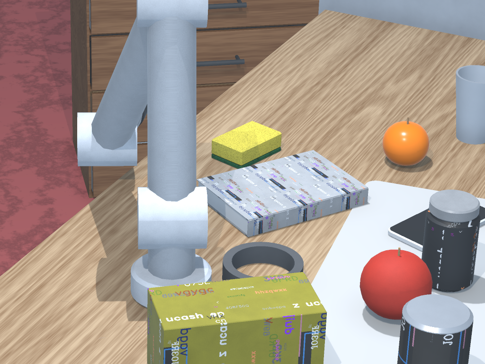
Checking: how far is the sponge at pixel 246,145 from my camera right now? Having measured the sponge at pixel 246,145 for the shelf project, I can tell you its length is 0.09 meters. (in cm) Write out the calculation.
True span ≈ 9.0 cm (from the question)
Edges: (216, 159), (277, 131)
Span in pixels = sqrt((277 - 216)^2 + (159 - 131)^2) = 67 px
Focal length ≈ 1530 px
Depth = focal length * true span / span in pixels = 1530 * 9.0 / 67 = 205.5 cm
